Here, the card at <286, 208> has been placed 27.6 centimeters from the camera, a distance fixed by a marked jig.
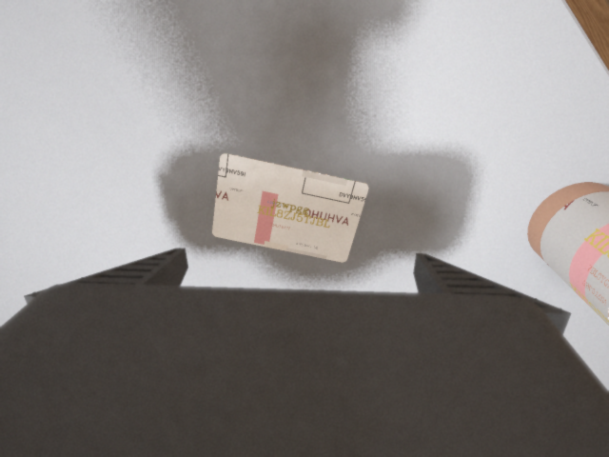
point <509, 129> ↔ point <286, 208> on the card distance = 15.9 centimeters
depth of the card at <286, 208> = 27.6 centimeters
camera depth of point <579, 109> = 23.7 centimeters
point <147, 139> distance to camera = 25.9 centimeters
